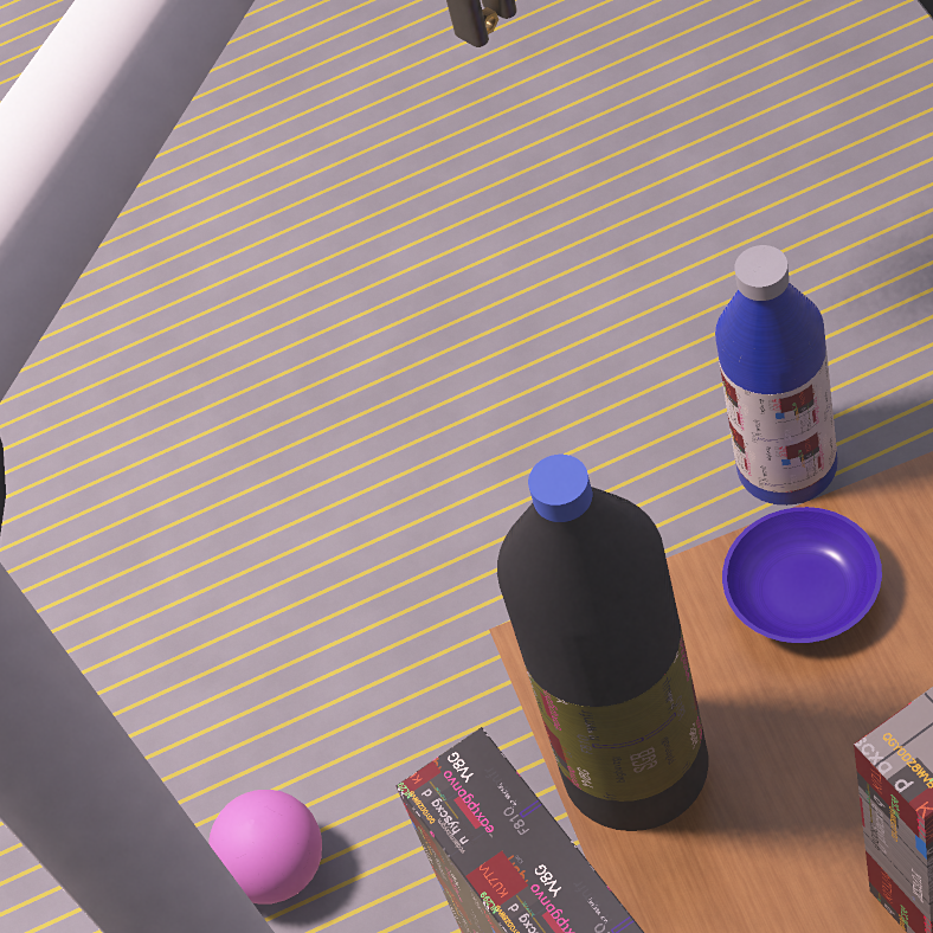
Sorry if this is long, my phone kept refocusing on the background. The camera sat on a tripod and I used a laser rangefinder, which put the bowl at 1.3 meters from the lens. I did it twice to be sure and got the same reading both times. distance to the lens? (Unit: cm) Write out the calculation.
Distance ≈ 130.0 cm (from the question)
Answer: 130.0 cm
